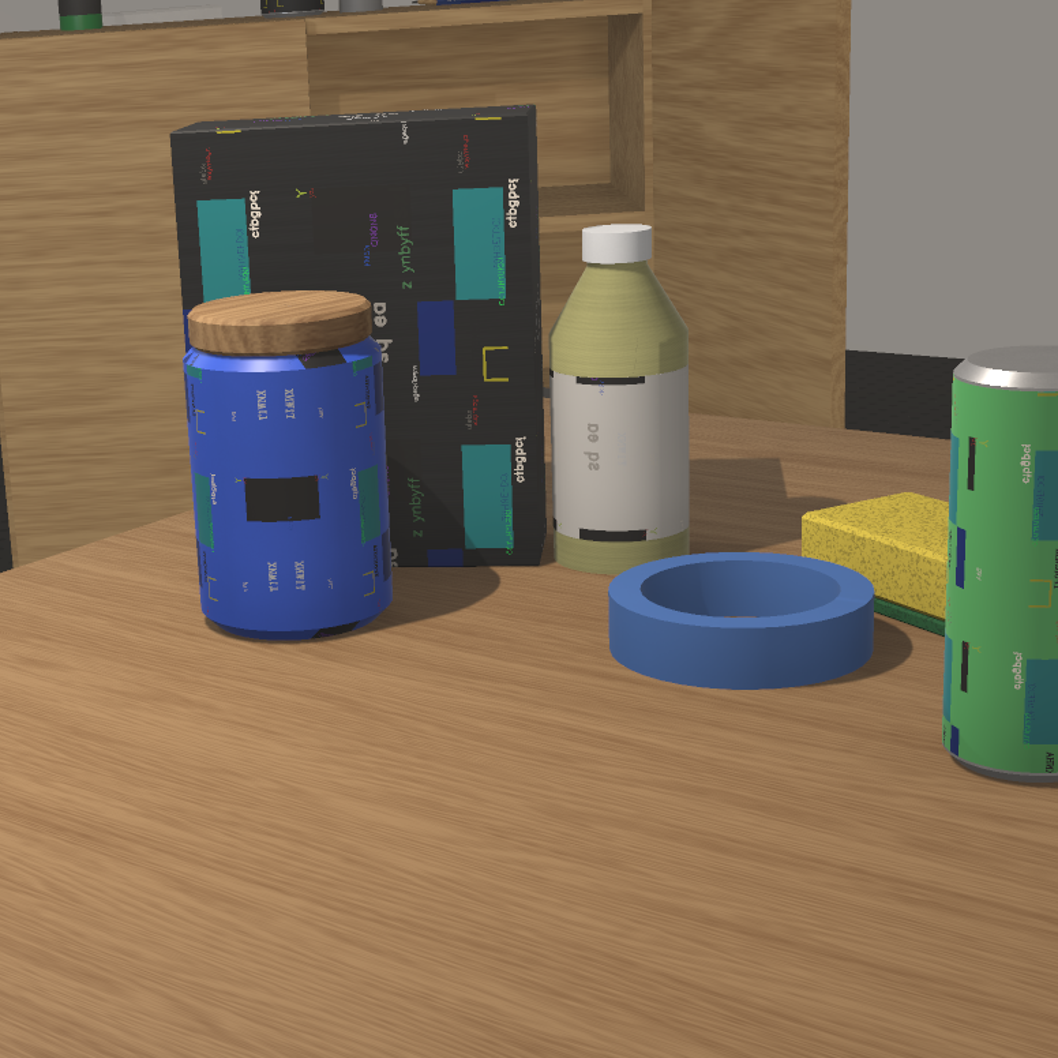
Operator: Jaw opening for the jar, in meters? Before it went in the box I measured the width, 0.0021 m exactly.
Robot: It looks closer to 0.08 m, so I'd double-check that 0.0021 m.
